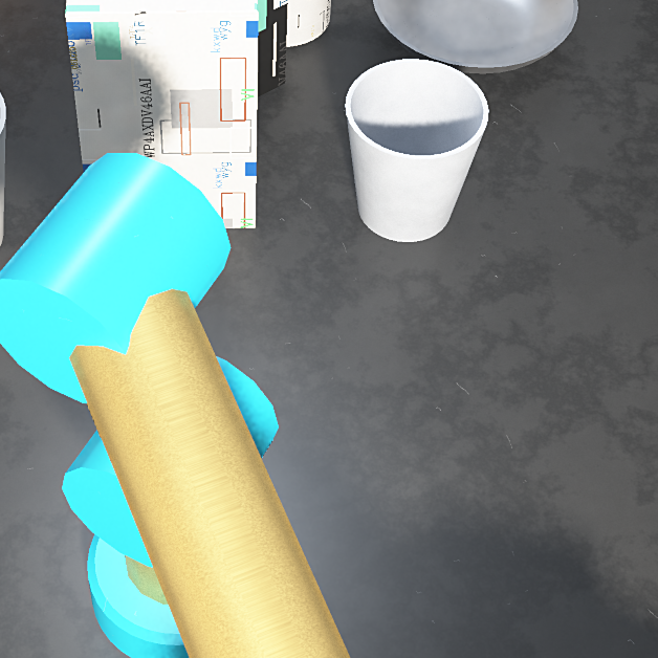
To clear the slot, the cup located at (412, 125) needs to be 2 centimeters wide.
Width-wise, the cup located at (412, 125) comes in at 7.5 centimeters.
